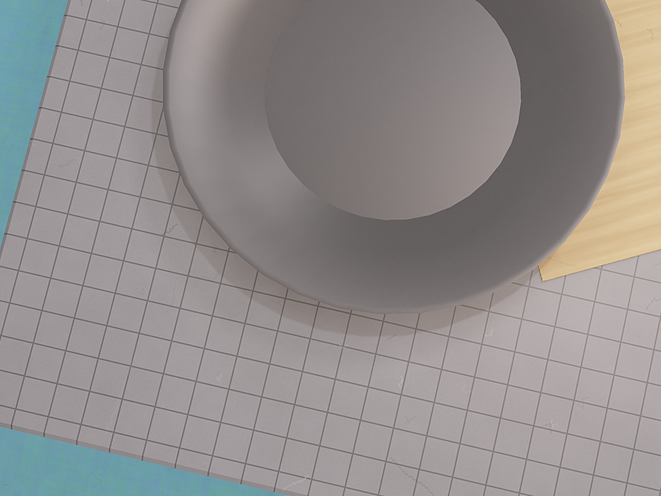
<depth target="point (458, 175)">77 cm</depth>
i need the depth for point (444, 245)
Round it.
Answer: 76 cm
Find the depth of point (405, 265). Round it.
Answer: 75 cm
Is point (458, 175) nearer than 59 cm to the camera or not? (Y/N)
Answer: N
